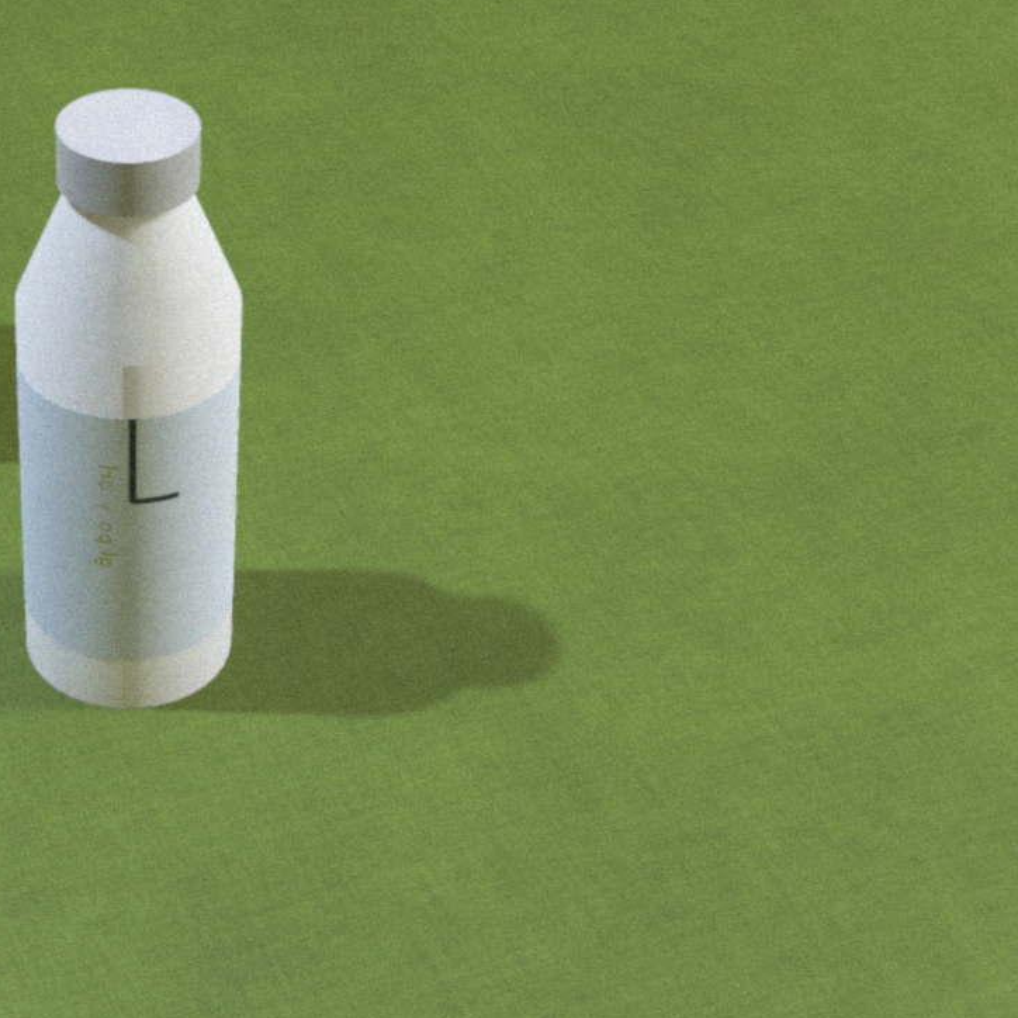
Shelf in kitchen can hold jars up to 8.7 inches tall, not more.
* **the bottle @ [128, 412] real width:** 1.9 inches
